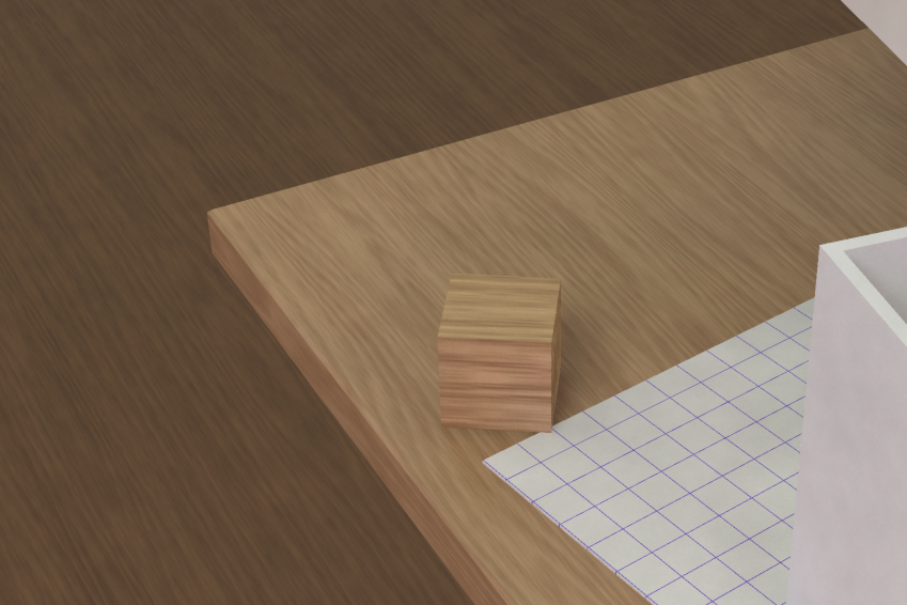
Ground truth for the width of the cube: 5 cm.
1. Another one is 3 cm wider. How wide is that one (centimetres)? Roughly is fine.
8 cm
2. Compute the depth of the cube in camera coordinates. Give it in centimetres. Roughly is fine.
roughly 81 cm
